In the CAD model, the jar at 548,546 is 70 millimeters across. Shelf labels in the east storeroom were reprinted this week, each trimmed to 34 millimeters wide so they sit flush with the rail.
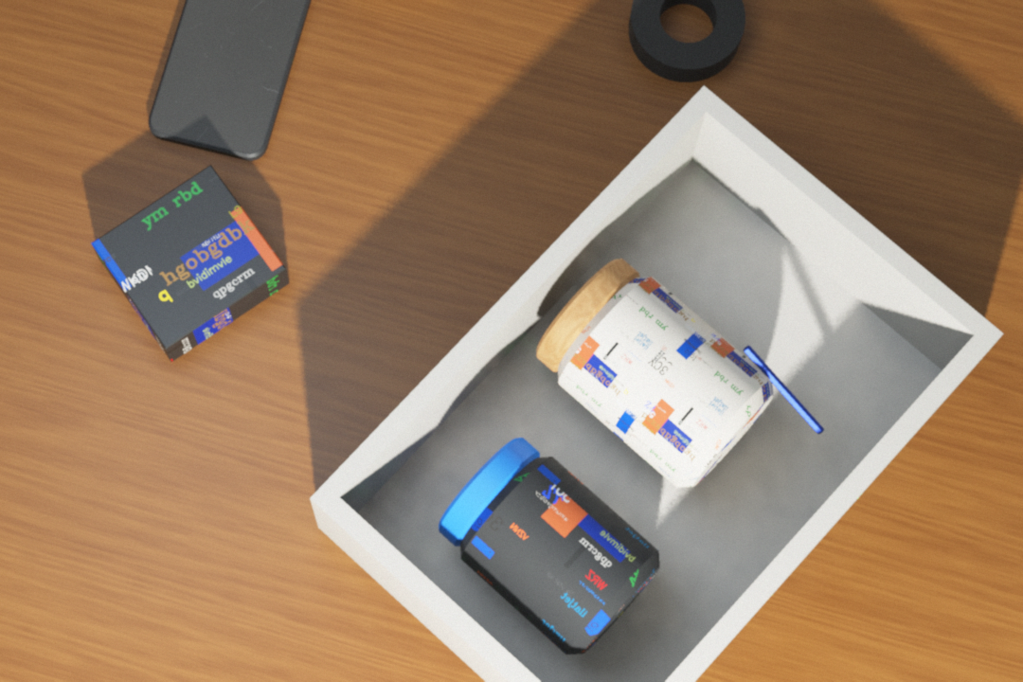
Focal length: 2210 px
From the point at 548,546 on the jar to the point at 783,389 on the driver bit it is 151 millimeters.
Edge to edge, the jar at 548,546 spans 70 millimeters.
